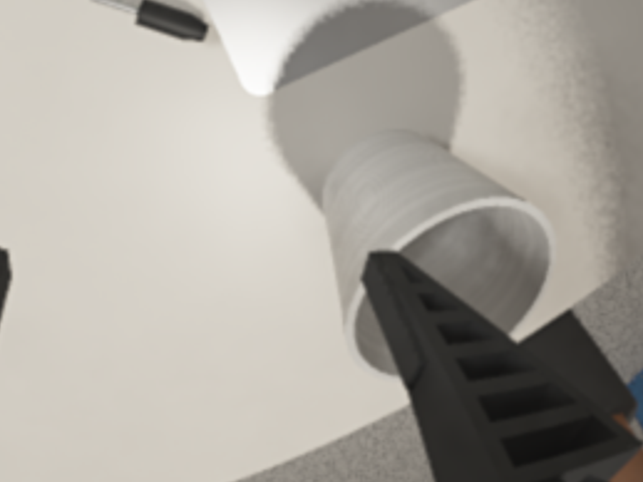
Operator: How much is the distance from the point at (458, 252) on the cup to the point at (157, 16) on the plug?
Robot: I get 6.3 inches.
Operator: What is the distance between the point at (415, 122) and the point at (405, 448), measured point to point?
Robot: Around 87.7 inches.
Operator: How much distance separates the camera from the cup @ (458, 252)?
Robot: Roughly 9.9 inches.
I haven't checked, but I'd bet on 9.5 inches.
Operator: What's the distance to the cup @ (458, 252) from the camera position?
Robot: Roughly 9.9 inches from the viewpoint.
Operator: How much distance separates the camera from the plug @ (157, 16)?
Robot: It's 6.9 inches away.
